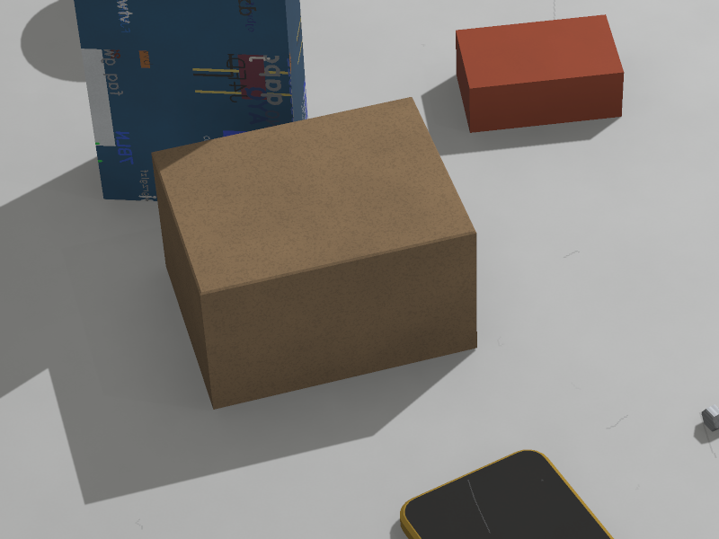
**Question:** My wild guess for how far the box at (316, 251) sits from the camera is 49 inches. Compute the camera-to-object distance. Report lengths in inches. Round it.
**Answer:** I'd estimate 39 inches.

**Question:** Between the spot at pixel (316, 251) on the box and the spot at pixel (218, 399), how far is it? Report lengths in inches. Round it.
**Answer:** I get 3 inches.

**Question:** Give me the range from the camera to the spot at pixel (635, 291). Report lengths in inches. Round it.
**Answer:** Close to 42 inches.

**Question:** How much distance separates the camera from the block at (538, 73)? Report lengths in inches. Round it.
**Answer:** Maybe 44 inches.

